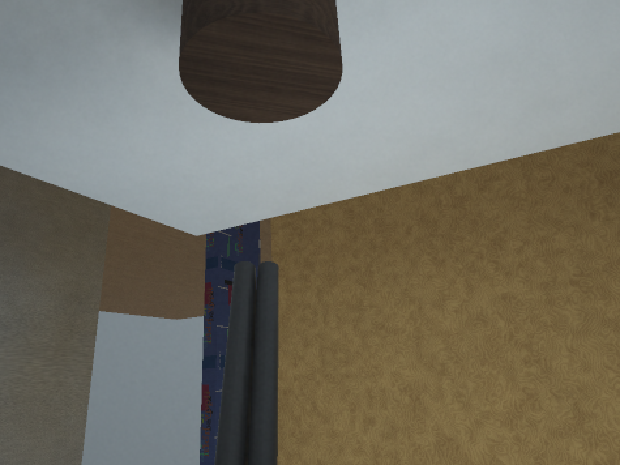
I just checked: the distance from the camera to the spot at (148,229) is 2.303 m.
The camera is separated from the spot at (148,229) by 2.303 m.
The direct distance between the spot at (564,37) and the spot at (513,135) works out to 0.112 m.
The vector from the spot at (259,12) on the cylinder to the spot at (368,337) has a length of 0.563 m.
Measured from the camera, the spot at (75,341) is 0.587 m away.
